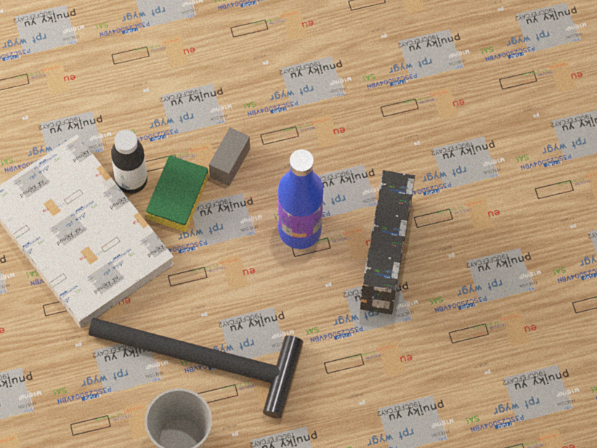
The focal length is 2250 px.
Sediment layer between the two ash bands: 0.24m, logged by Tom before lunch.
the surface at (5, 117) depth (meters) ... 3.17
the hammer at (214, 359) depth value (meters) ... 3.01
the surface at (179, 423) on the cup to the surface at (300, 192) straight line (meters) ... 0.35
